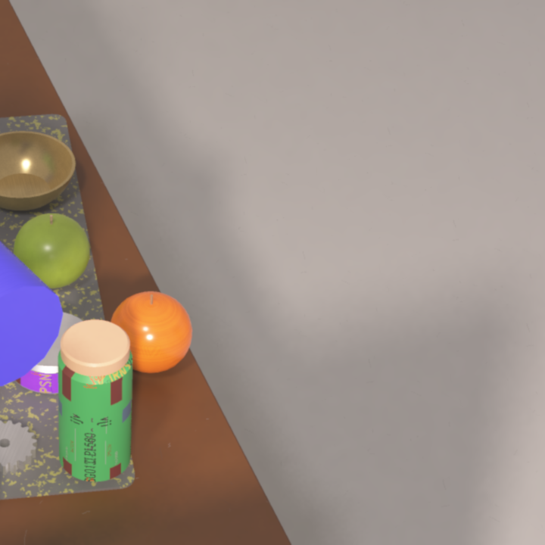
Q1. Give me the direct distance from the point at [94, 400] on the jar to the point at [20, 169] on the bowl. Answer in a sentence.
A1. Going straight from the point at [94, 400] on the jar to the point at [20, 169] on the bowl covers 0.47 m.

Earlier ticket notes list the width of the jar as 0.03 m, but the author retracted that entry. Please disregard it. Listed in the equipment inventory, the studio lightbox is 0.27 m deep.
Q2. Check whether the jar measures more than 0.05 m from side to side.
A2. Yes.

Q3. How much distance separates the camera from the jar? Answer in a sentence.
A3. In camera coordinates, the jar has a depth of 1.79 m.

